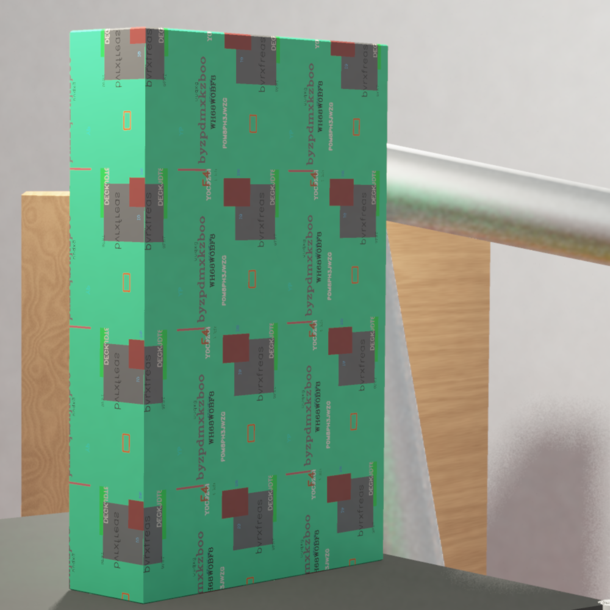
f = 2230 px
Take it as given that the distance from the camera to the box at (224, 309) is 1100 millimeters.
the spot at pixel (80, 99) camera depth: 1086 millimeters
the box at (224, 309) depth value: 1100 millimeters
